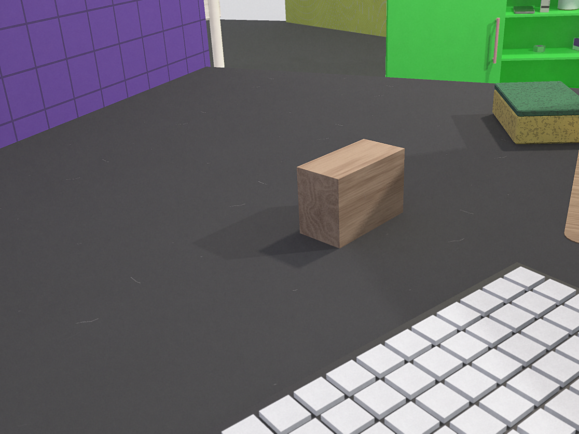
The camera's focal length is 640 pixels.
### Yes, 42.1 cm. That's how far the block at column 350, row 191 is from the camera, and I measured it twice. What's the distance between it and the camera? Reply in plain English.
Measured from the camera, the block at column 350, row 191 is 42.1 cm away.

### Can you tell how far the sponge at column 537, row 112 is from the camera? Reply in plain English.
Along the camera's viewing axis, the sponge at column 537, row 112 is 57.6 cm out.

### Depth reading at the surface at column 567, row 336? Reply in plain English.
Along the camera's viewing axis, the surface at column 567, row 336 is 30.7 cm out.

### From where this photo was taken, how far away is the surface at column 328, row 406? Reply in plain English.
The camera sees the surface at column 328, row 406 at a depth of 27.2 cm.

